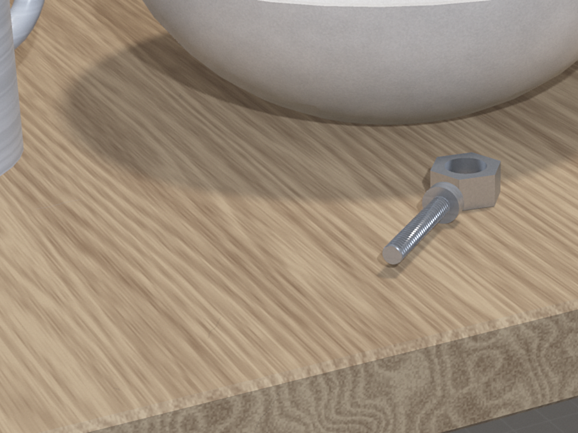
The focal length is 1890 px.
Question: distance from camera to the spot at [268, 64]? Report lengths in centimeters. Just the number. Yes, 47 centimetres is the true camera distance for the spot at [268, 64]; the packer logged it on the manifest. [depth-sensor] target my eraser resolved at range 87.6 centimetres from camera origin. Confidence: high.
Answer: 47

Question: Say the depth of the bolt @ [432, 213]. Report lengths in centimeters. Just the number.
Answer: 42.9

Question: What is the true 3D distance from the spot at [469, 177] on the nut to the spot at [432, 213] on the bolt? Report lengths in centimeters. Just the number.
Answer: 1.9

